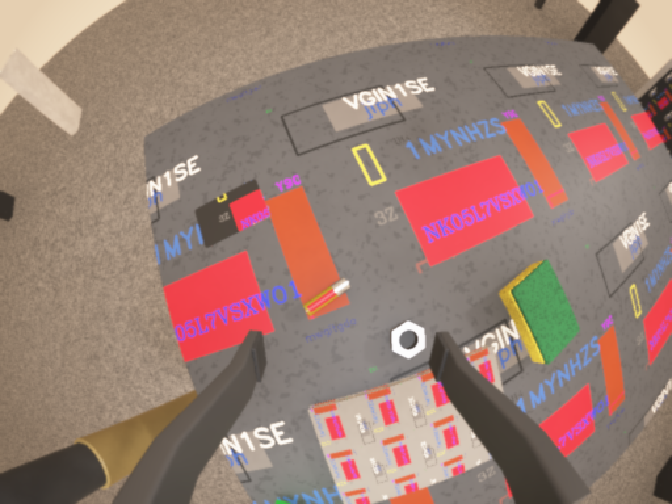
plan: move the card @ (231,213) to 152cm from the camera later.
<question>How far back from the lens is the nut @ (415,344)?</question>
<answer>about 26cm</answer>
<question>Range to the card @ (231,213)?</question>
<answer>about 31cm</answer>
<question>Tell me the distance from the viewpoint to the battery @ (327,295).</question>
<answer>about 27cm</answer>
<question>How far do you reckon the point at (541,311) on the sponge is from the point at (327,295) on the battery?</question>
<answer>about 23cm</answer>
